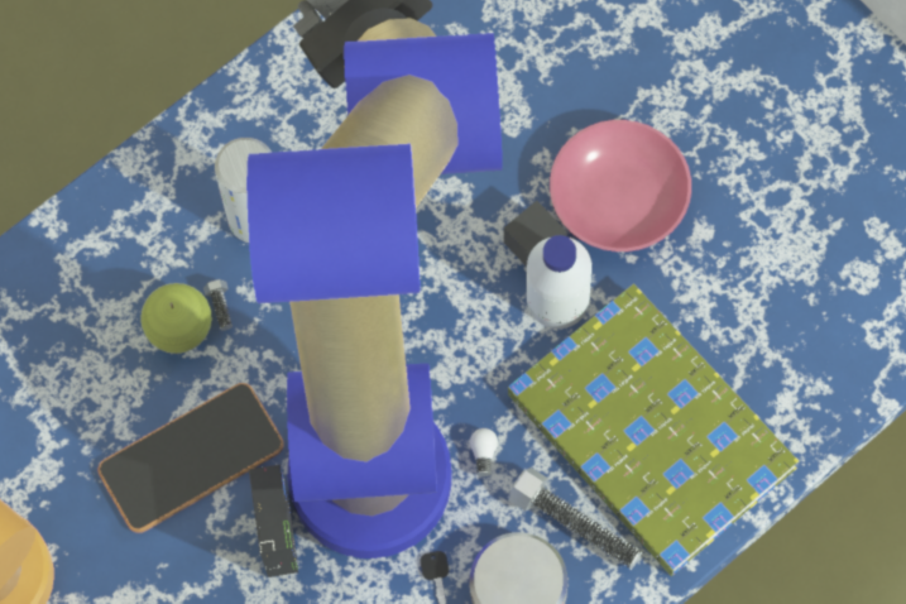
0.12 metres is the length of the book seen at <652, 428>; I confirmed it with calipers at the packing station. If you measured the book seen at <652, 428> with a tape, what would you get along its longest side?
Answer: The longest visible dimension of the book seen at <652, 428> is 0.12 metres.
